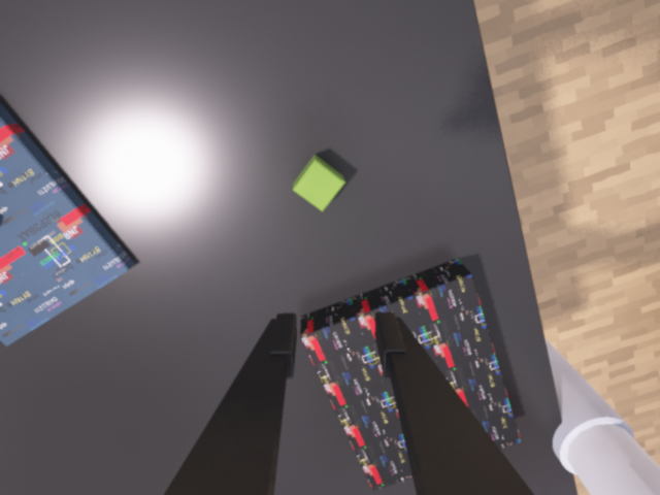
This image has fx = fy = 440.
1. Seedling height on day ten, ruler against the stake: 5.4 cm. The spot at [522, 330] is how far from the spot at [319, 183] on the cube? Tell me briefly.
About 28.5 cm apart.
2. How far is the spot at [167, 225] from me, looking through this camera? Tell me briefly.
The depth is 42.8 cm.
